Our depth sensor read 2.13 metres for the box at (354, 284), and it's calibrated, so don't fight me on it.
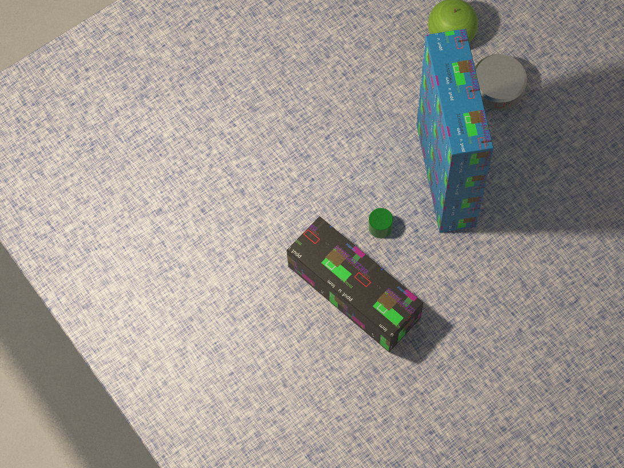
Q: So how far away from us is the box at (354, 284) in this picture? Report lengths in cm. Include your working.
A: Depth ≈ 213.0 cm, as given
Answer: 213.0 cm
